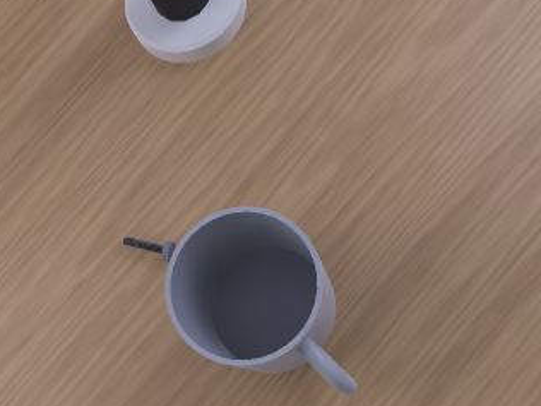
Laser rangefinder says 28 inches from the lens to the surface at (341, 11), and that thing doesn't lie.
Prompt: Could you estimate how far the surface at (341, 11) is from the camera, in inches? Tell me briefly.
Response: Based on your figure, 28 inches.

